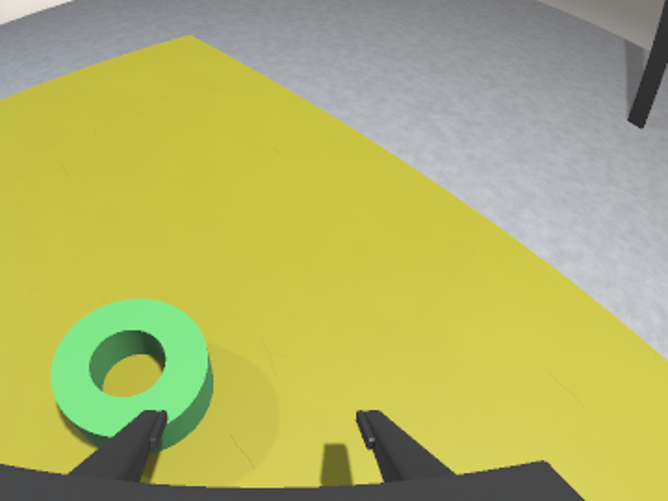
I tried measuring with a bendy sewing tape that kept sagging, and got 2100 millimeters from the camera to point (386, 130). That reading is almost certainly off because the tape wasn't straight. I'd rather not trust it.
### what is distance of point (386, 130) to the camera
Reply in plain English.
The camera is 2020 millimeters from point (386, 130).

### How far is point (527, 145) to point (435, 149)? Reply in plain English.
It comes to 465 millimeters.

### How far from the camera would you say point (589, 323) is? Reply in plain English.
It's roughly 229 millimeters from the lens.

